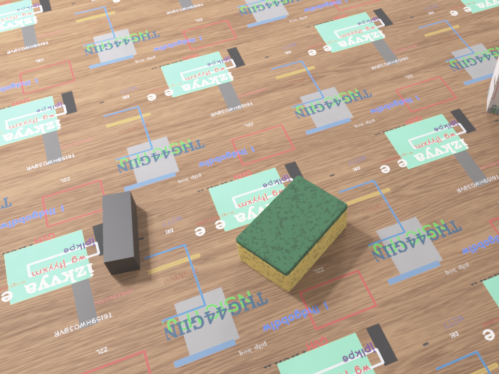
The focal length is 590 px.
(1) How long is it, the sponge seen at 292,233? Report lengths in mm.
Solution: 104
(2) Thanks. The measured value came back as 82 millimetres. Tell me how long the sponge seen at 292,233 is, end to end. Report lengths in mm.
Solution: 82
